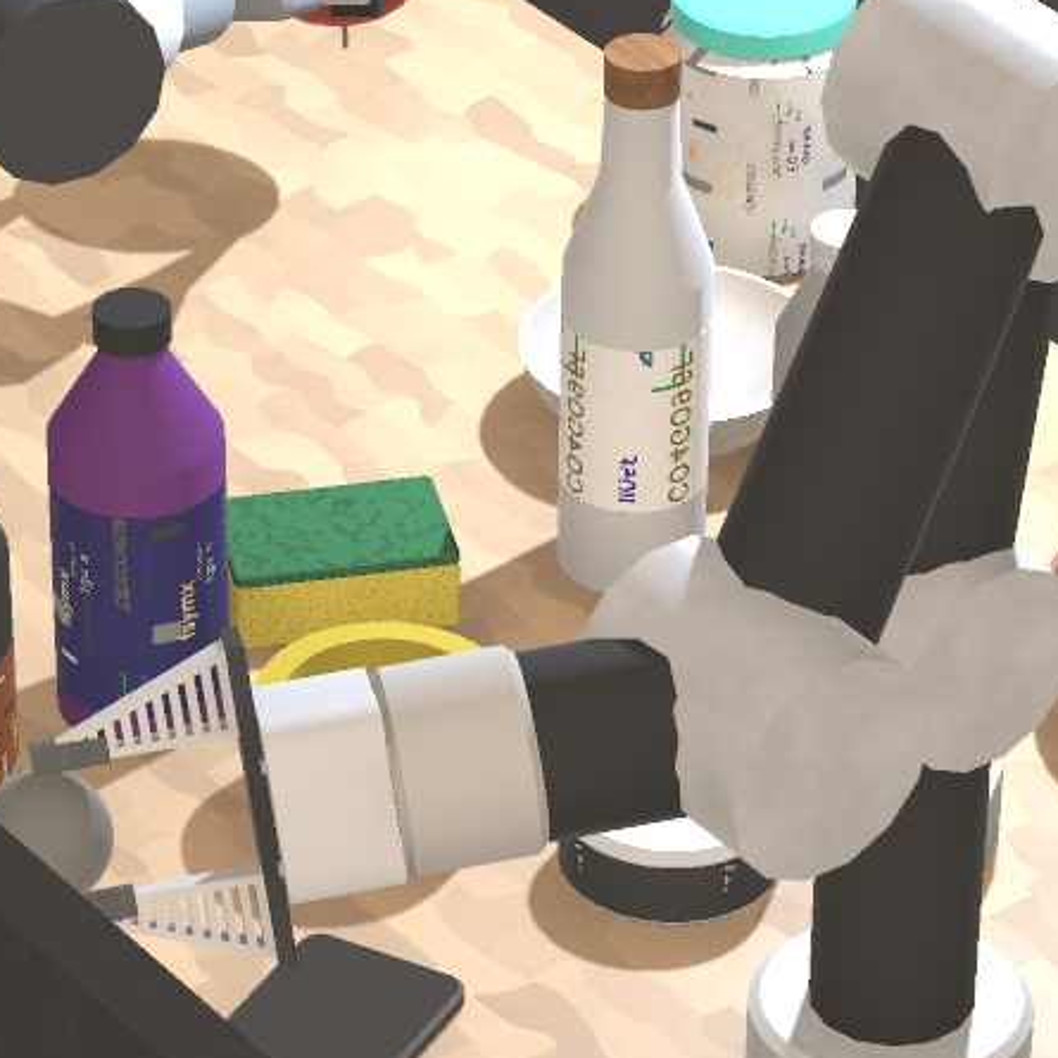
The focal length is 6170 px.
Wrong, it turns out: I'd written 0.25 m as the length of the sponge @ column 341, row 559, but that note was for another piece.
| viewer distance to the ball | 1.9 m. |
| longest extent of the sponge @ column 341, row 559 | 0.09 m. |
